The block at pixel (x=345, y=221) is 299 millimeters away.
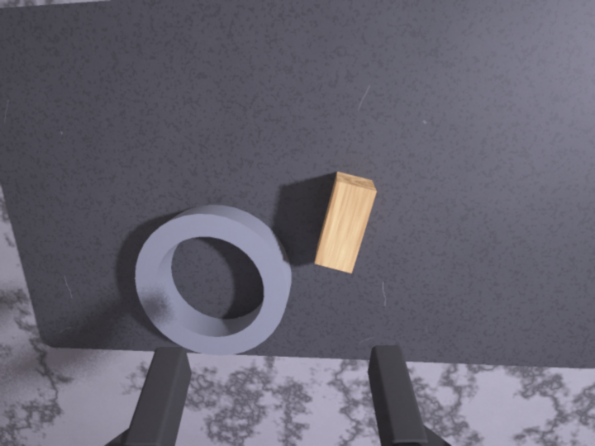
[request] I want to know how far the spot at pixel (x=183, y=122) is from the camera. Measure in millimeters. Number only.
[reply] 335
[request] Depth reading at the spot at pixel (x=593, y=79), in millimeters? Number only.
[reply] 292
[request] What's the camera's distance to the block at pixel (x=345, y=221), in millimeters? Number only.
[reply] 299
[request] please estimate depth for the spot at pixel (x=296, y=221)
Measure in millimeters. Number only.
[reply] 350
